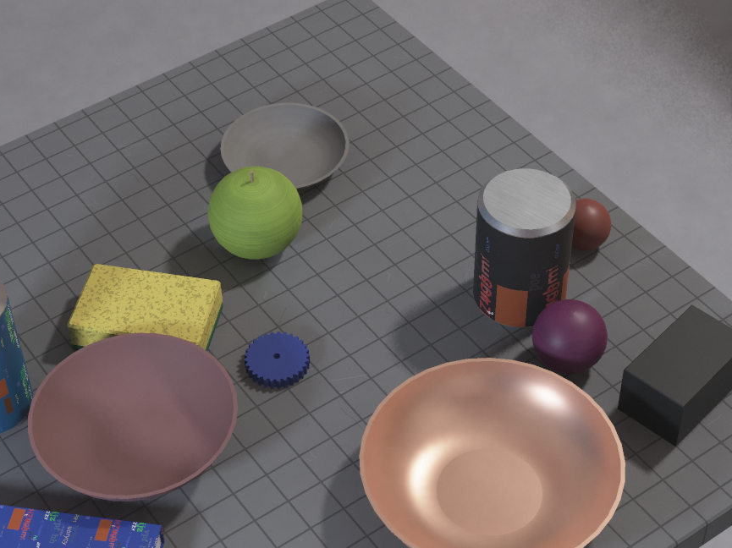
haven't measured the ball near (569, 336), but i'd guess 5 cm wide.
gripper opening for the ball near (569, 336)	6 cm
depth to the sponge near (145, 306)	125 cm
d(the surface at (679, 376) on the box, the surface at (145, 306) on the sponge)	41 cm
